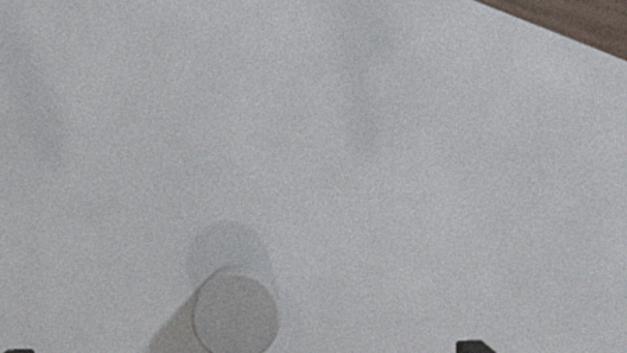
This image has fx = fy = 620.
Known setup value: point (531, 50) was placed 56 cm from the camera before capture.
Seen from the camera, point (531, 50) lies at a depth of 56 cm.
